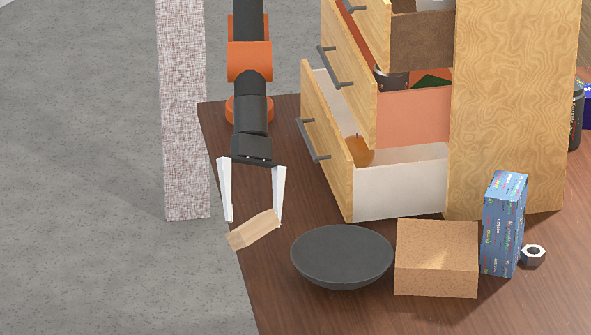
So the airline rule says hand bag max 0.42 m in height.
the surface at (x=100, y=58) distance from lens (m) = 5.64
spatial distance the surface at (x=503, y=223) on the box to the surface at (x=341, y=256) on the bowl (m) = 0.3
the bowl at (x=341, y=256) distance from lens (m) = 3.15
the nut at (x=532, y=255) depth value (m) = 3.13
